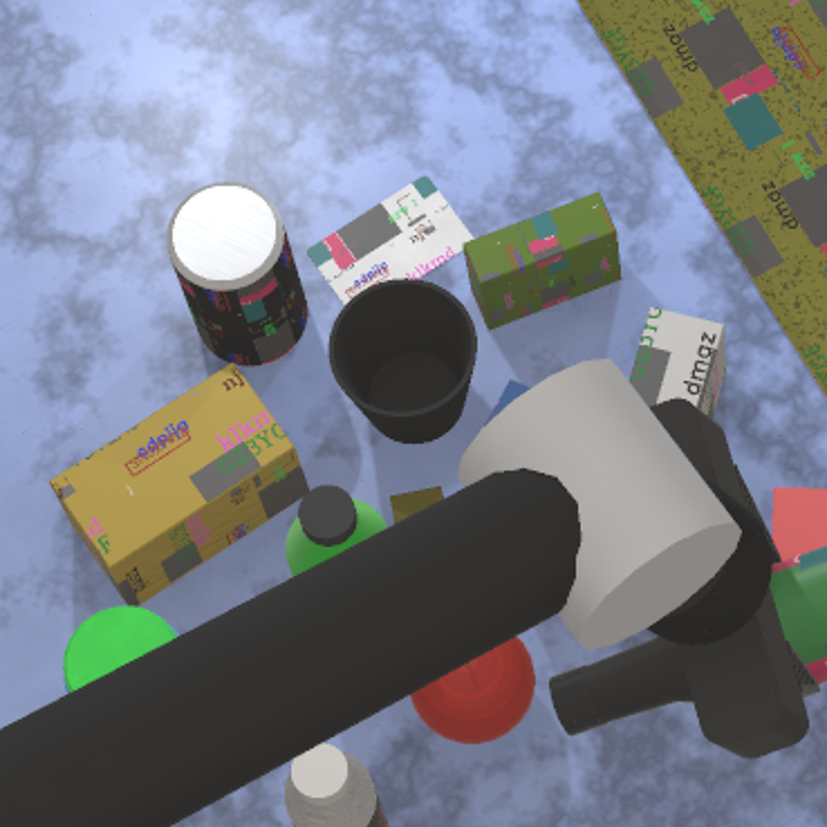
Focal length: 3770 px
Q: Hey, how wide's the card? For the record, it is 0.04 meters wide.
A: 0.04 meters
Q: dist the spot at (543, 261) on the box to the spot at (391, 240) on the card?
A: 0.1 meters
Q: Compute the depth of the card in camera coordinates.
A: 1.87 meters
